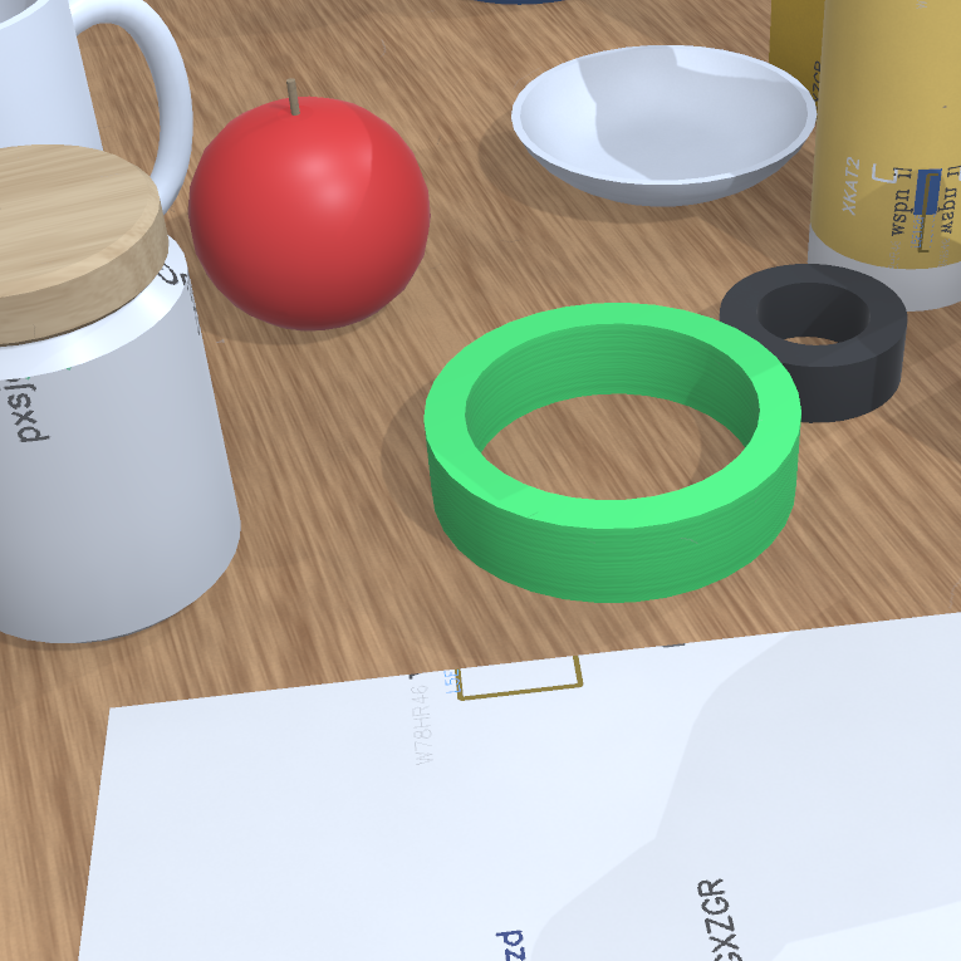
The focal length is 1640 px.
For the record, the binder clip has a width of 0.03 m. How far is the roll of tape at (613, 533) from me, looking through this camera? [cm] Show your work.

Real size ≈ 9.2 cm
Edge pixels: (427, 452), (798, 452)
Size in the image = 798 − 427 = 371 px
Distance = focal length × real size / size in the image = 1640 × 9.2 / 371 = 40.7 cm
